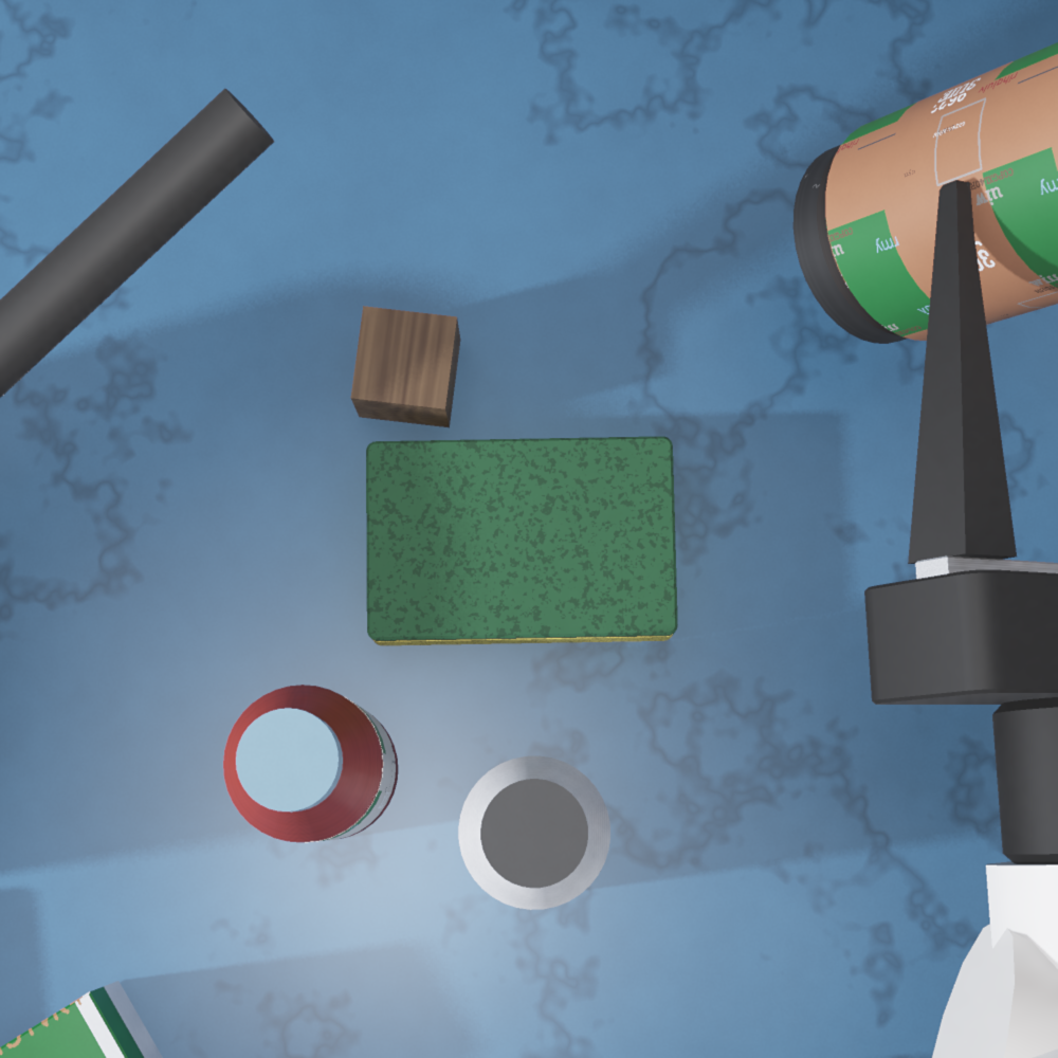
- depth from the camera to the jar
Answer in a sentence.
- The depth is 0.602 metres.
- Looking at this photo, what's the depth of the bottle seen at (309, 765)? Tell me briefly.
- Looks like 0.579 metres.
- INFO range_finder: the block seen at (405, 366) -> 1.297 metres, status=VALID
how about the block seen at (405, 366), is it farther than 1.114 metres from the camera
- Yes.
